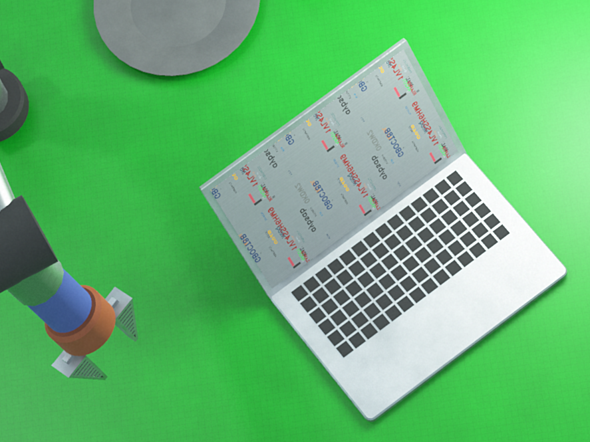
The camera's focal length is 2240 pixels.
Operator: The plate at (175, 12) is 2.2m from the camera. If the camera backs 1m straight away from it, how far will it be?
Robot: 3.2m.
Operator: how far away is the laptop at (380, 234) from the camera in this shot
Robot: About 2.08m.
